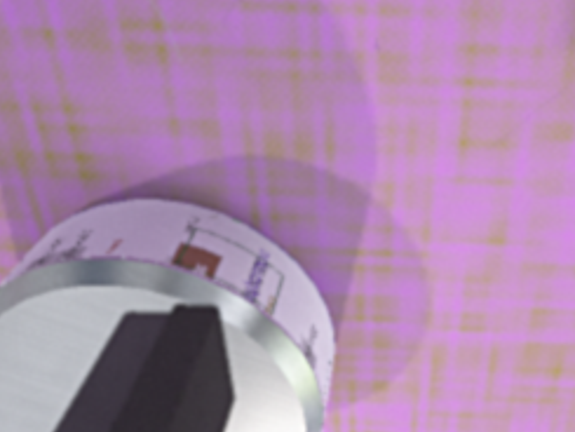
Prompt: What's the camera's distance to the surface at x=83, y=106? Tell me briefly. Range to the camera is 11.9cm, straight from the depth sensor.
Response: 11.9cm.

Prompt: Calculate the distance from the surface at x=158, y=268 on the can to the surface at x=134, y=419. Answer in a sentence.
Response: I get 5.5cm.

